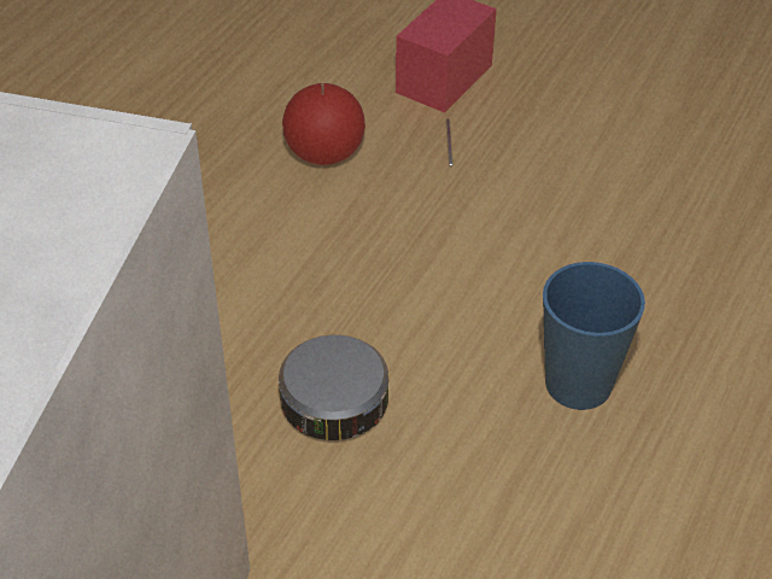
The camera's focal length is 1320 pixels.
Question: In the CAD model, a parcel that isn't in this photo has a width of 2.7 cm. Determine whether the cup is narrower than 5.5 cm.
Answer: No.

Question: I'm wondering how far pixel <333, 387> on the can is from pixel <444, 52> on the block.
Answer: Approx. 39.5 cm.

